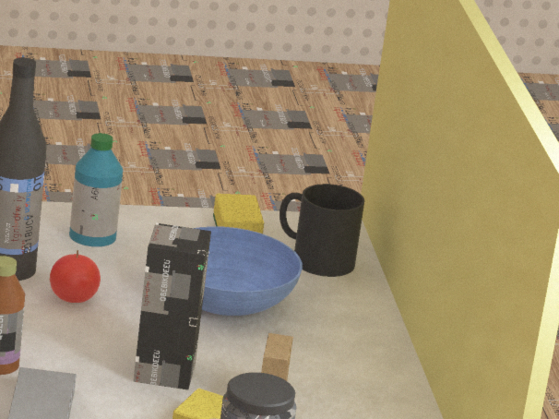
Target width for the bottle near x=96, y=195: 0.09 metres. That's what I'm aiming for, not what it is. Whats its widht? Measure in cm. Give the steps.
Depth ≈ 362.5 cm
Edge pixels: (74, 187), (120, 192)
Size in pixels = √((120 - 74)² + (192 - 187)²) = 46 px
Focal length ≈ 2640 px
Real size = depth · size in pixels / focal length = 362.5 · 46 / 2640 = 6.3 cm
